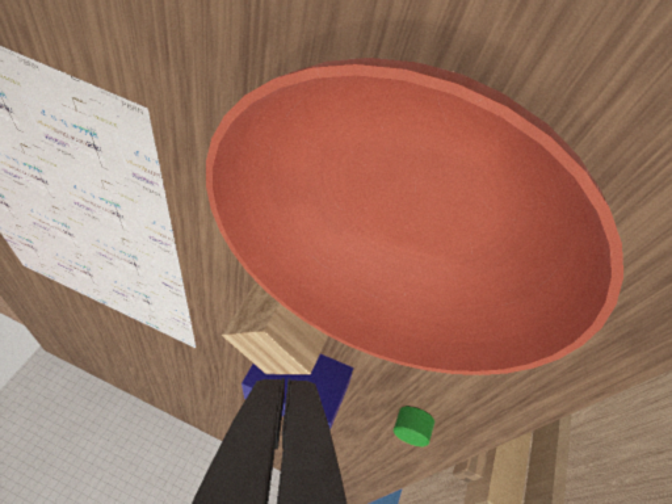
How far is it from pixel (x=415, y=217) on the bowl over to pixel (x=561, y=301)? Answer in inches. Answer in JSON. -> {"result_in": 2.7}
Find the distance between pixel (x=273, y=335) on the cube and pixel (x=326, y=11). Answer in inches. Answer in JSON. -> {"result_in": 7}
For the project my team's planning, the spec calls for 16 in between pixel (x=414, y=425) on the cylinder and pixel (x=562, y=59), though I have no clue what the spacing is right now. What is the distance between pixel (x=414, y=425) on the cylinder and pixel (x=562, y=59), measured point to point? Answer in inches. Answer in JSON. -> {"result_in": 11.4}
